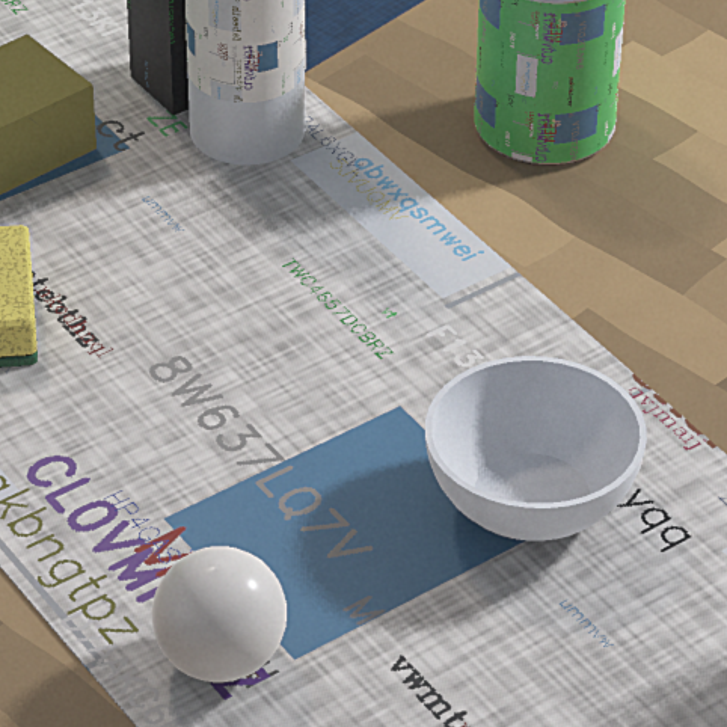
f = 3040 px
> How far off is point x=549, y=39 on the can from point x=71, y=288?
0.27 m.
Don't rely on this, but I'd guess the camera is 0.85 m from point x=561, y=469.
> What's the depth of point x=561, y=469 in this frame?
1.39 m.
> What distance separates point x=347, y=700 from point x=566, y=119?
0.38 m.
